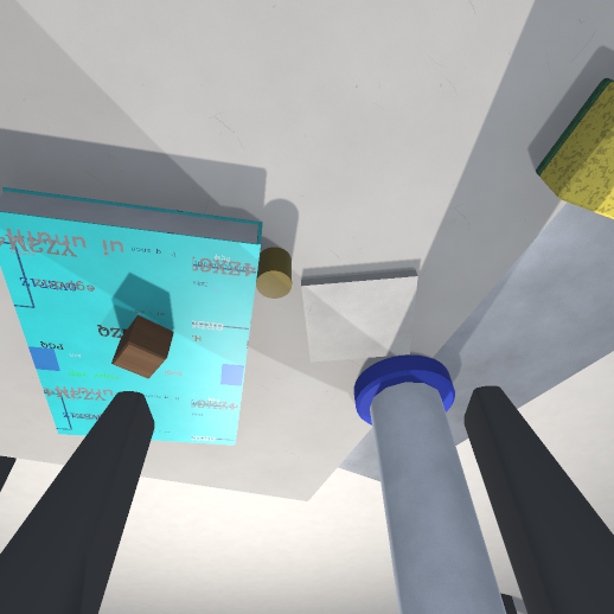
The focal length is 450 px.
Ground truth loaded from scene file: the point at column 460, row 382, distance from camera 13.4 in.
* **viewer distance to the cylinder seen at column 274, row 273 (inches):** 9.4
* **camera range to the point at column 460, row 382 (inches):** 13.4
